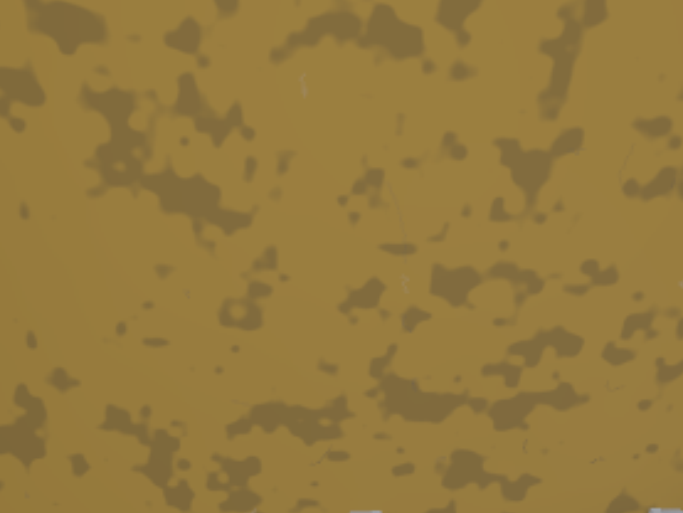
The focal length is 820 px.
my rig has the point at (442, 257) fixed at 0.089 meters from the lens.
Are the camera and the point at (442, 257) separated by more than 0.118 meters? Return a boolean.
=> false
